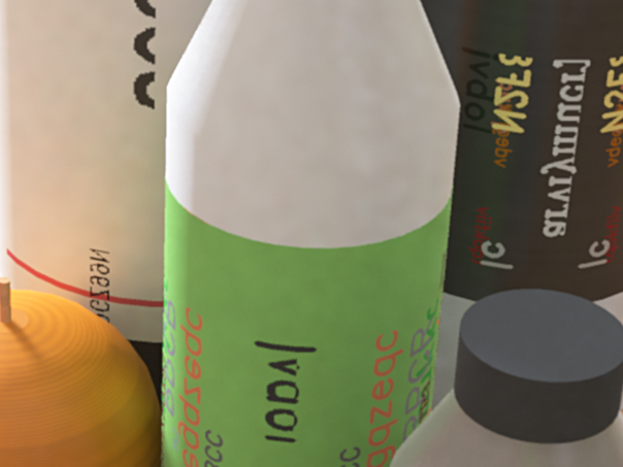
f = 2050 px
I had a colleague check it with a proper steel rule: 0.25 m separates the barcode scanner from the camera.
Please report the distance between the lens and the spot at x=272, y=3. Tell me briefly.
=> 0.38 m or so.
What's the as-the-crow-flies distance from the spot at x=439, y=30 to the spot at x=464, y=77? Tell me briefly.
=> ~0.012 m
